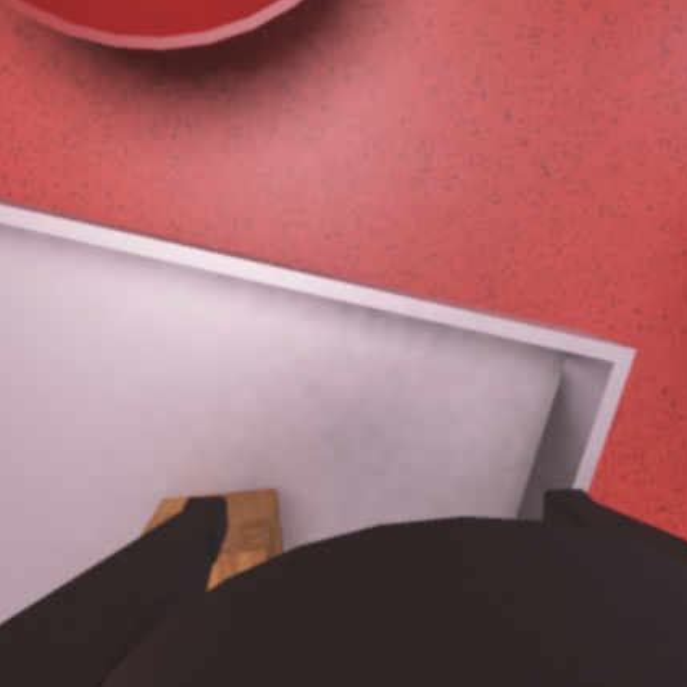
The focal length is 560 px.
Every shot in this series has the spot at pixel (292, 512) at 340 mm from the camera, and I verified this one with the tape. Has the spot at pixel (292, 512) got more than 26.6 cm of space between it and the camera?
Yes.

